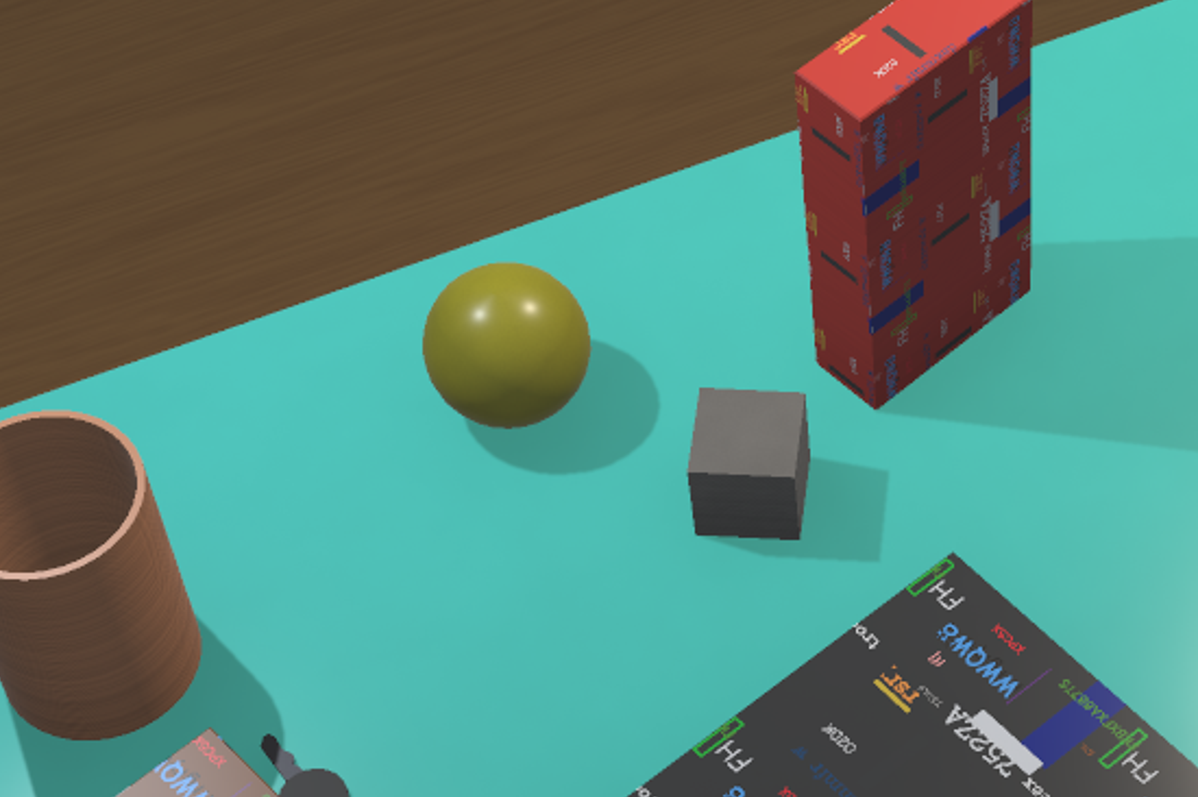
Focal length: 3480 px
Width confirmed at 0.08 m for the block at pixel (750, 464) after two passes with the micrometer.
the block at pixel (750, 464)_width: 0.08 m
